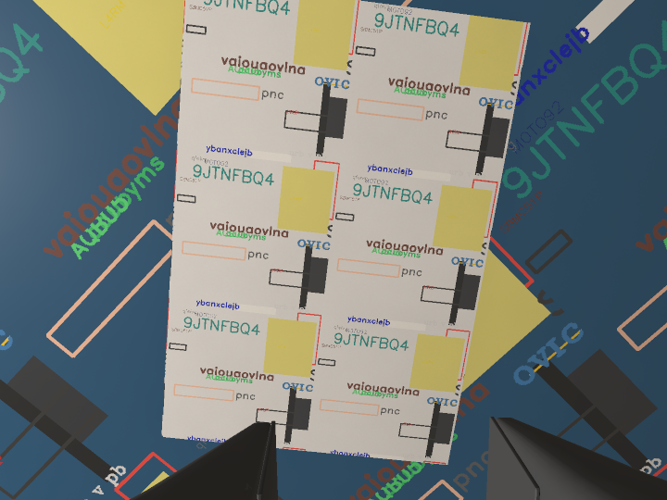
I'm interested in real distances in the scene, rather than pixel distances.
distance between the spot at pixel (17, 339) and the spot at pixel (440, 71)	23 centimeters
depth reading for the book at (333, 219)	24 centimeters
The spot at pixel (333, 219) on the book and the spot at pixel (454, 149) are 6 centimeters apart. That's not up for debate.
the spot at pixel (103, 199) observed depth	24 centimeters
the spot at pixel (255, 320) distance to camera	24 centimeters
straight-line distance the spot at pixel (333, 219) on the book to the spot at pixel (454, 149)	6 centimeters
